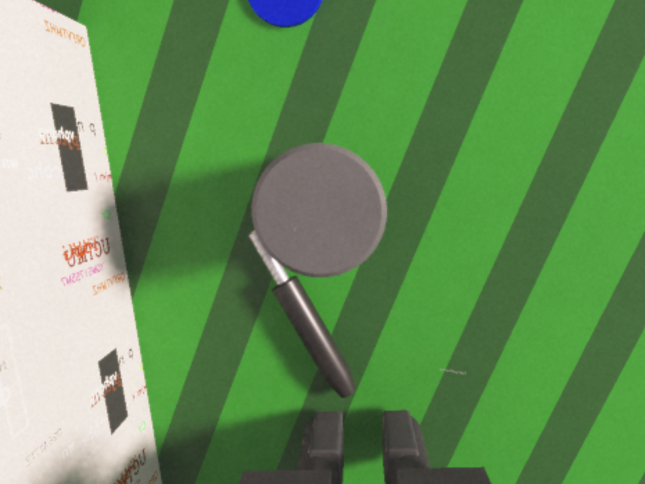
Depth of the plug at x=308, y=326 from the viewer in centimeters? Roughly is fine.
14

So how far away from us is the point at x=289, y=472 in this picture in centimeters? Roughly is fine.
11

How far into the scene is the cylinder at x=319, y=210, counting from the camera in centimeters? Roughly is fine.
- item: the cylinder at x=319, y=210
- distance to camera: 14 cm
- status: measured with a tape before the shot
14

